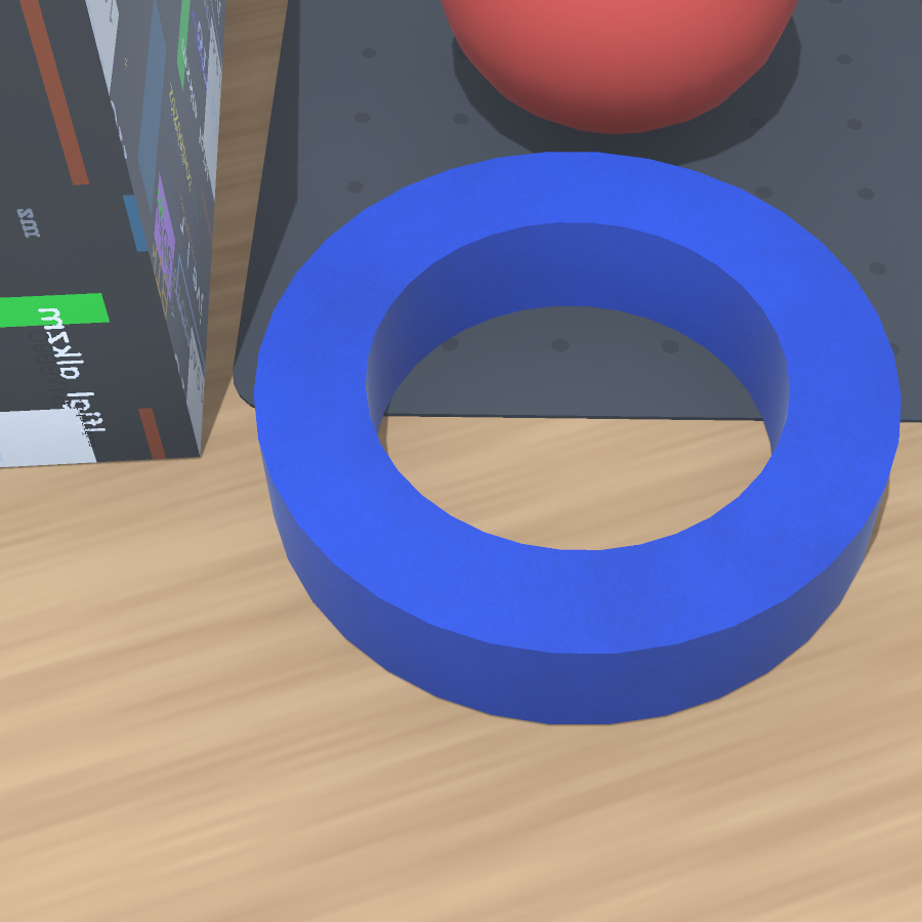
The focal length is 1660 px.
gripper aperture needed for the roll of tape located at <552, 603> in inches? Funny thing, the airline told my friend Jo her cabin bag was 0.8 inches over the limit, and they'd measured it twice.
About 4.4 inches.
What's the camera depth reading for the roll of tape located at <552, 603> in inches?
About 10.6 inches from the camera.
